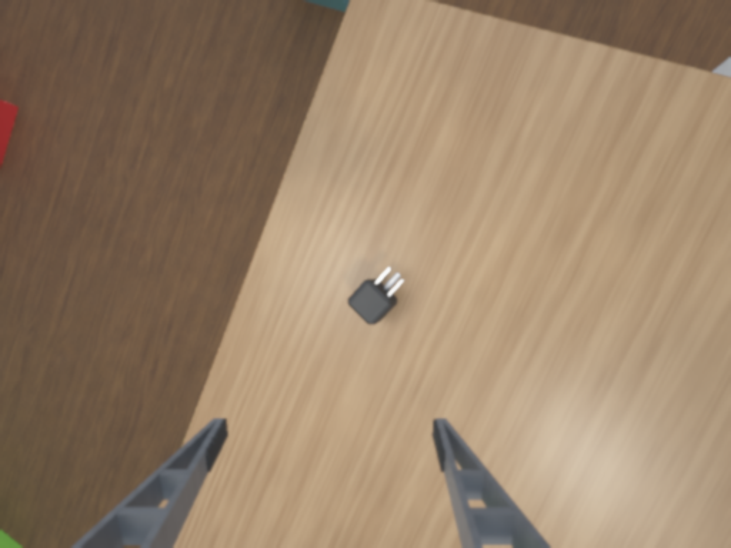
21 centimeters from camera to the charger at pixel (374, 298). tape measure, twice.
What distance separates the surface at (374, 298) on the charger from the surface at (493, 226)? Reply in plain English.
It comes to 7.8 centimeters.

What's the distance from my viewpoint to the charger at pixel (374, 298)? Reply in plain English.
Based on your figure, 21 centimeters.

